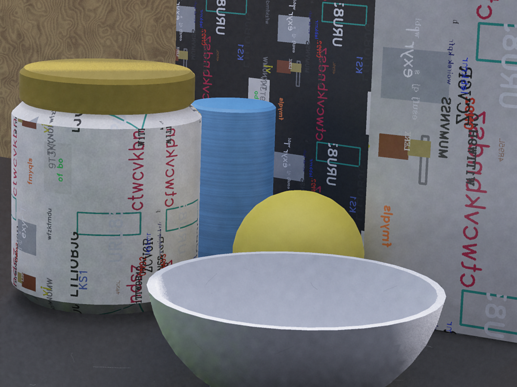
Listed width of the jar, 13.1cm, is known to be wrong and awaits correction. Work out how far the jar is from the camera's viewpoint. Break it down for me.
Physical size ≈ 8.2 cm
Edges: (11, 185), (199, 187)
Apparent size = sqrt((199 - 11)^2 + (187 - 185)^2) = 188 px
Focal length ≈ 1560 px
Distance = focal length * physical size / apparent size = 1560 * 8.2 / 188 = 68.0 cm
